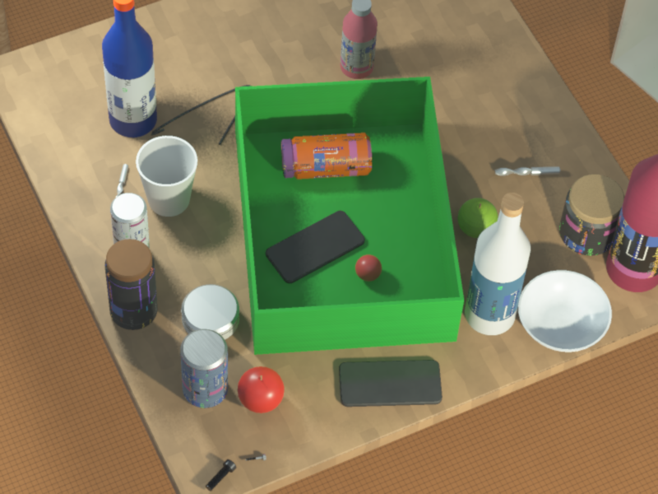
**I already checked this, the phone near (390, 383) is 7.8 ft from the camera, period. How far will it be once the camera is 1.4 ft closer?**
It works out to 6.4 ft.

